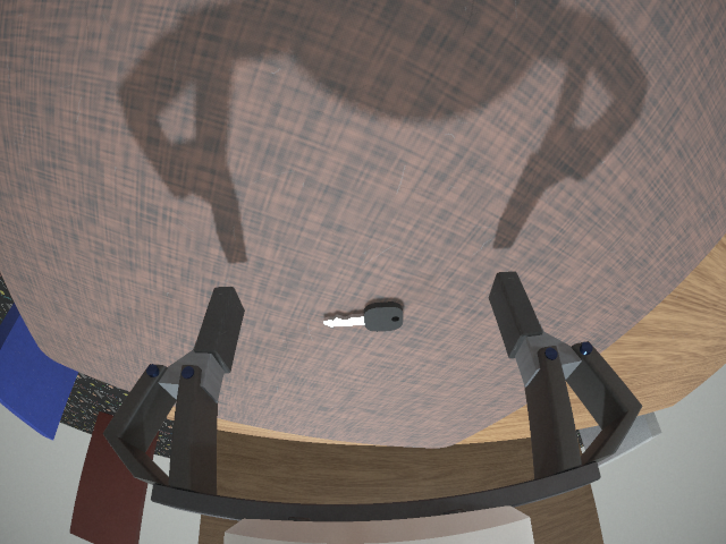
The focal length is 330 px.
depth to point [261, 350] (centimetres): 18.1
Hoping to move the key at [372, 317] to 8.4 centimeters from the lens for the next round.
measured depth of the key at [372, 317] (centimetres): 15.7
